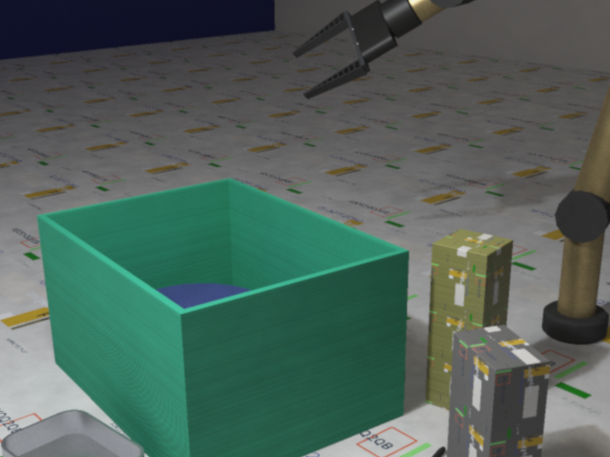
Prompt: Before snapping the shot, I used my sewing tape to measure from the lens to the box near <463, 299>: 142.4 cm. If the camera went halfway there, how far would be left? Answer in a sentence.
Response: That comes to 71.2 cm.

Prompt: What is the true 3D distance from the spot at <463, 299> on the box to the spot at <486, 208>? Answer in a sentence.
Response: Taking depth into account, the spot at <463, 299> on the box and the spot at <486, 208> are 118.2 cm apart.

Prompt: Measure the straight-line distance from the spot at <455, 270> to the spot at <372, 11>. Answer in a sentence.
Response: The direct distance between the spot at <455, 270> and the spot at <372, 11> works out to 68.7 cm.

